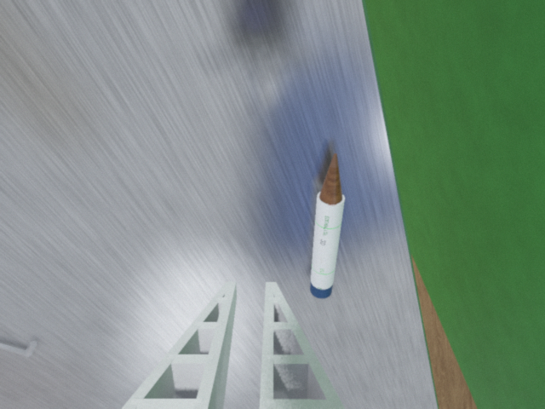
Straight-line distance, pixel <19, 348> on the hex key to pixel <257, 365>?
It's about 24.2 centimeters.
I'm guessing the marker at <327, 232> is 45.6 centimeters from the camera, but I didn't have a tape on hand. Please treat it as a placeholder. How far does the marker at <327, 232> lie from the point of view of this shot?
That's 24.8 centimeters.
